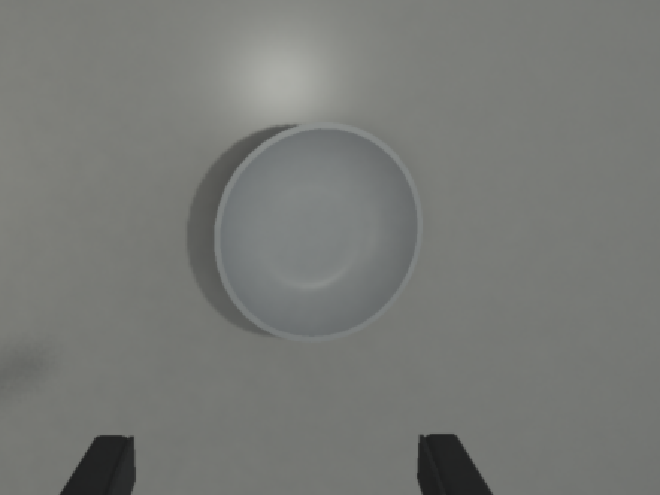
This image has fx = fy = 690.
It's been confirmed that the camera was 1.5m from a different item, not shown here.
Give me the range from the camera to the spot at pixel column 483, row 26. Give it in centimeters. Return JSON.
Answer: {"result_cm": 37.5}
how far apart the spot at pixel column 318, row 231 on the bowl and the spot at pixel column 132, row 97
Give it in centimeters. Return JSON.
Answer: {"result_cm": 11.4}
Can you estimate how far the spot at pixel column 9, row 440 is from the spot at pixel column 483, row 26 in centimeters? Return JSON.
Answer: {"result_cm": 31.9}
